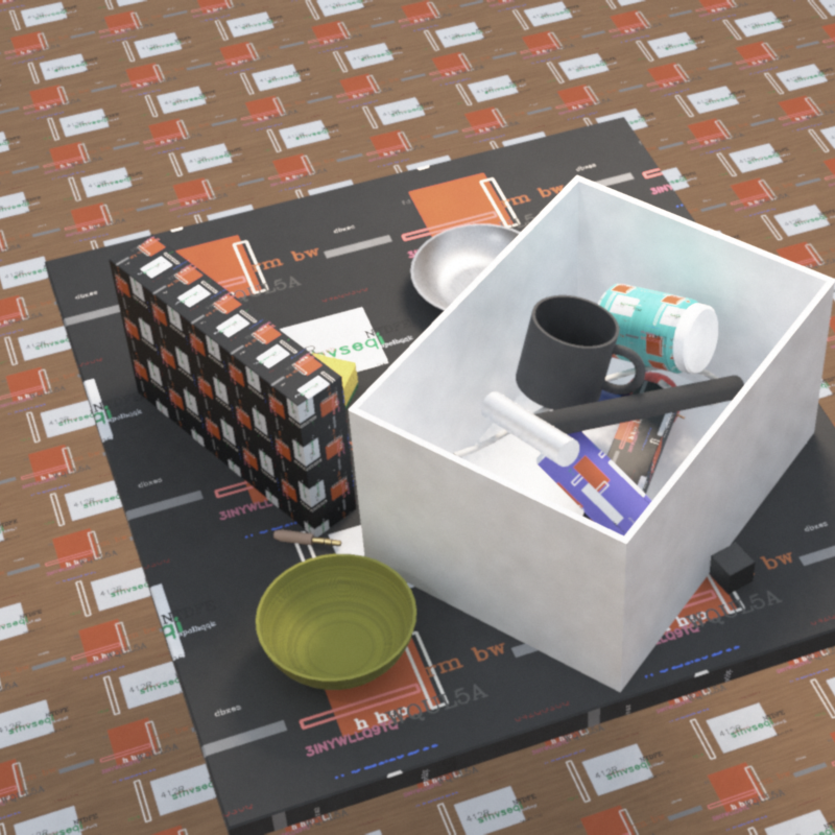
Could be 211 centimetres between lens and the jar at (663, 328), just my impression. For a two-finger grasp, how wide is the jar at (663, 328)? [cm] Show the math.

Depth ≈ 197.7 cm
Endpoints: (617, 321), (715, 343)
Size in the image = sqrt((715 - 617)^2 + (343 - 321)^2) = 100 px
Focal length ≈ 1970 px
Actual size = depth * size in the image / focal length = 197.7 * 100 / 1970 = 10.0 cm
